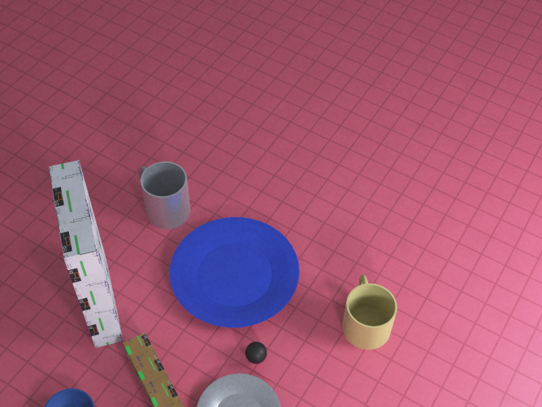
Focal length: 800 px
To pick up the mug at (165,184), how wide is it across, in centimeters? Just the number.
9
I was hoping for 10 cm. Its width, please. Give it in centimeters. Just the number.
9
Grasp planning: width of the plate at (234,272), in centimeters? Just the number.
25
